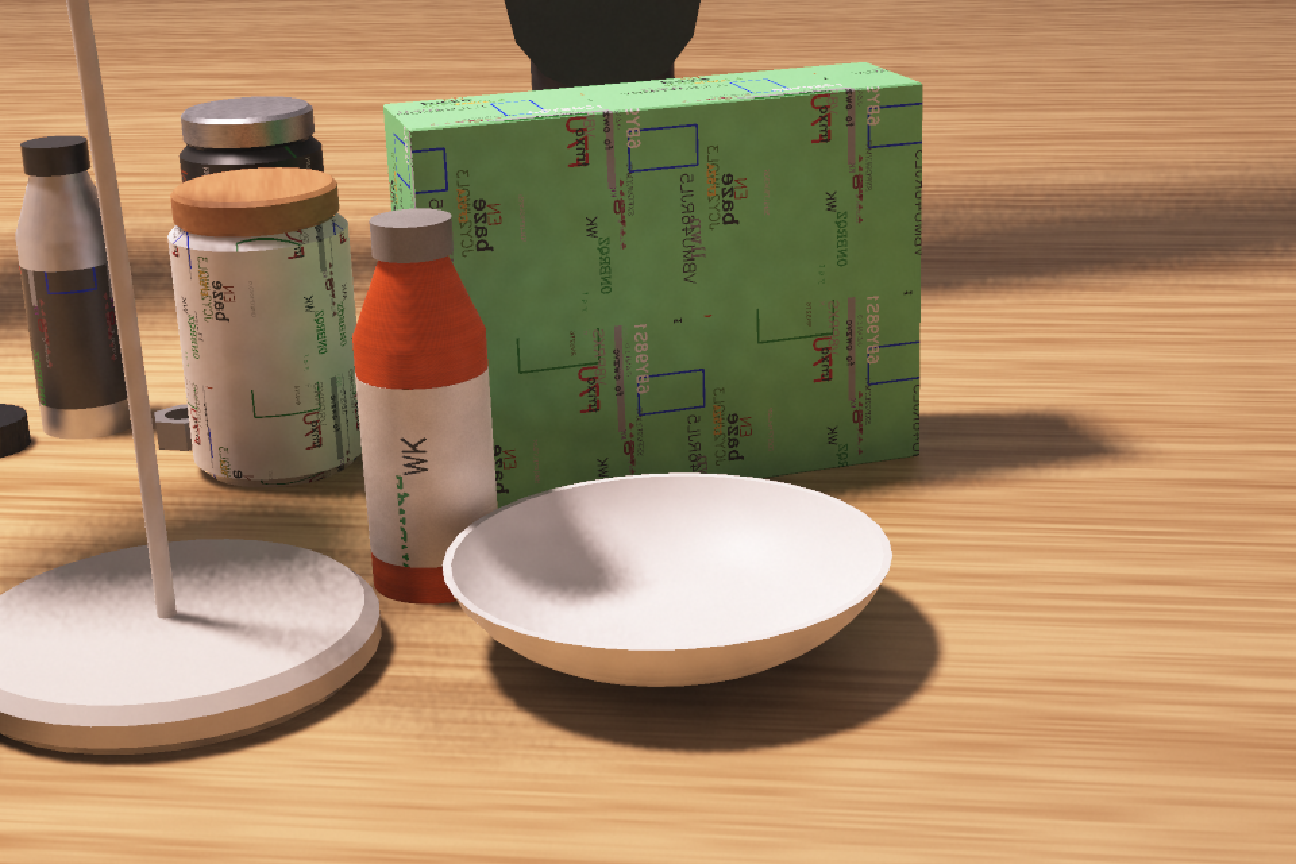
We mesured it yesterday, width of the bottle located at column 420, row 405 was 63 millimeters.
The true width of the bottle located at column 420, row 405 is 63 millimeters.
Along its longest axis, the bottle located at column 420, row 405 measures 190 millimeters.
